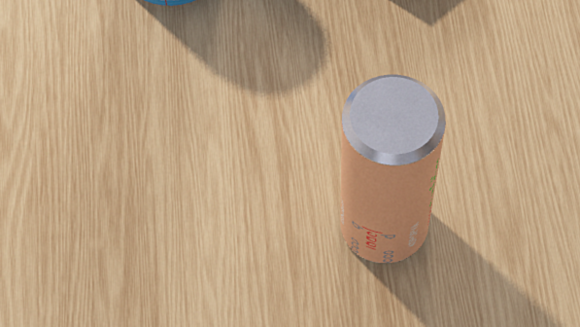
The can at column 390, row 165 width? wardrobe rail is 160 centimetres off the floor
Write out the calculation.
Distance ≈ 63.1 cm
Opposite edges: (341, 167), (437, 171)
Size in pixels = sqrt((437 - 341)^2 + (171 - 167)^2) = 96 px
Focal length ≈ 1200 px
True size = distance * size in pixels / focal length = 63.1 * 96 / 1200 = 5.0 cm
